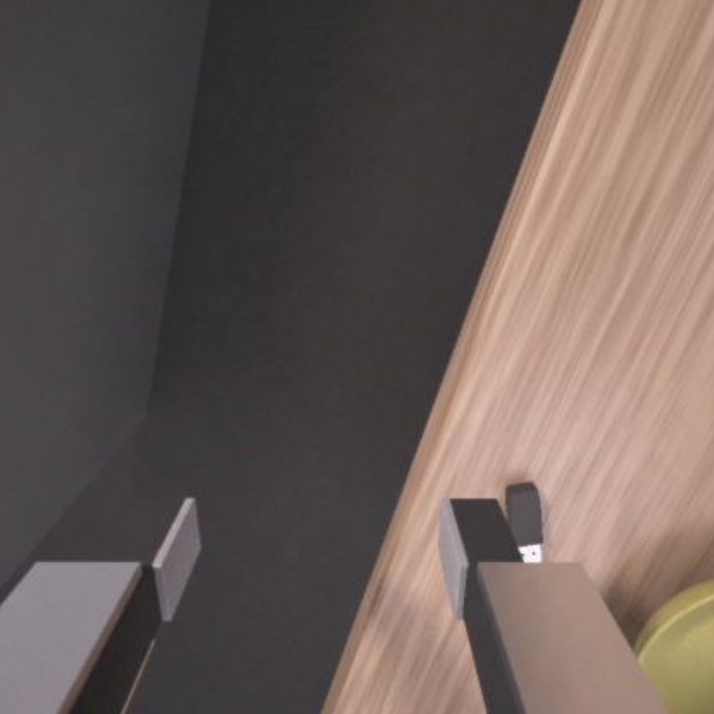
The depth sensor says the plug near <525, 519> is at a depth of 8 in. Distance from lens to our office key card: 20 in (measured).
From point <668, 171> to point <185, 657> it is 46.9 in.
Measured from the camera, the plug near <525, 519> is 8 in away.
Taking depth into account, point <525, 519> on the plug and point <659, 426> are 2.4 in apart.
